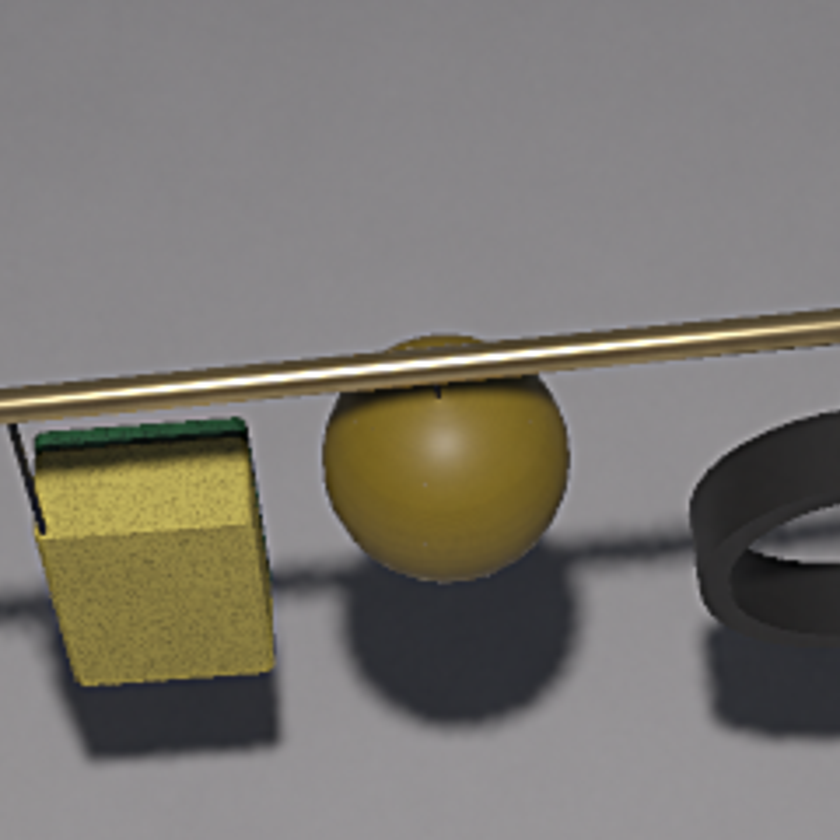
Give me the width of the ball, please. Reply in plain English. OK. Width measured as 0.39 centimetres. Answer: That 0.39 centimetres doesn't fit this picture. I'd estimate 6.4 centimetres.
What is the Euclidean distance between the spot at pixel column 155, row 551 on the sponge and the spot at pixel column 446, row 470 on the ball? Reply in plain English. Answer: My estimate is 9.9 centimetres.
